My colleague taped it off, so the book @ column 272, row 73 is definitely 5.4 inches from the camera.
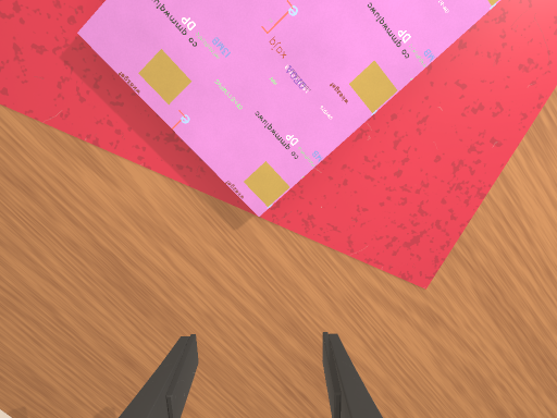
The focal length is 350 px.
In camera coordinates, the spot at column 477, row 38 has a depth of 5.7 inches.
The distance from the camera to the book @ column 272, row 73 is 5.4 inches.
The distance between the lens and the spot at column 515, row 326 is 7.3 inches.
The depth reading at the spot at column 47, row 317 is 6.8 inches.
